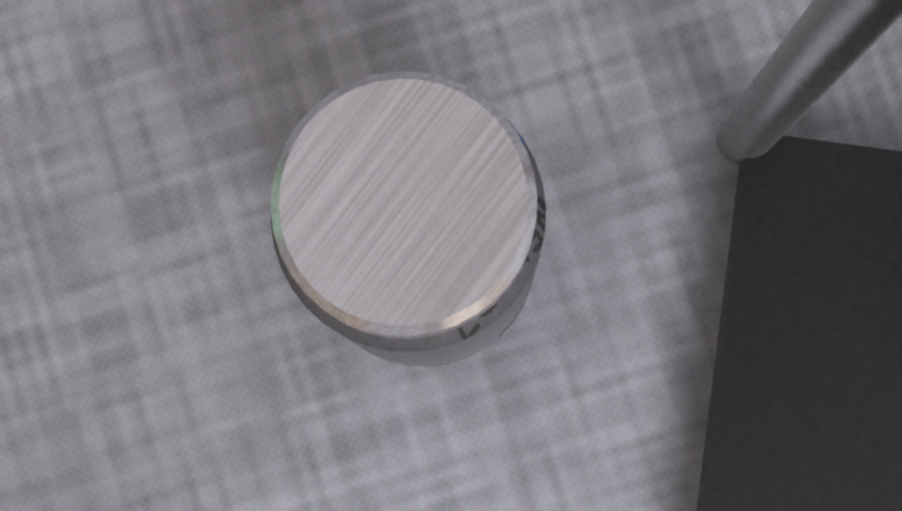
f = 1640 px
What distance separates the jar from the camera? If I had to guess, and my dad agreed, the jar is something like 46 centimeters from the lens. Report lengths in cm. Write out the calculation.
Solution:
Actual span ≈ 6.2 cm
Edge pixels: (290, 138), (528, 290)
Apparent span = sqrt((528 - 290)^2 + (290 - 138)^2) = 282 px
Depth = focal length * actual span / apparent span = 1640 * 6.2 / 282 = 36.1 cm
